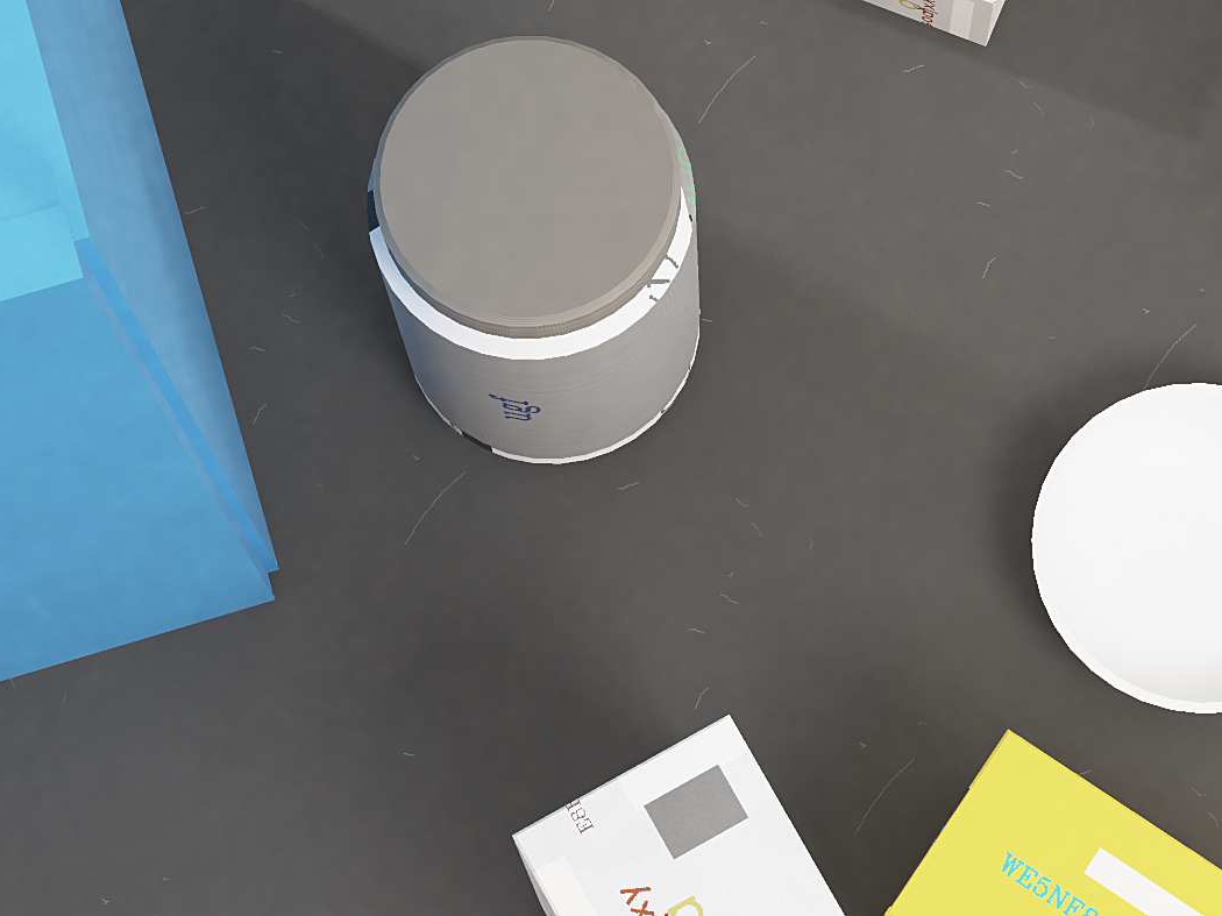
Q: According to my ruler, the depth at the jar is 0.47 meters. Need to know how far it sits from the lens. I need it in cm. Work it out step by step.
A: Distance from the camera = 47.0 cm (given)
So the depth is 47.0 cm.
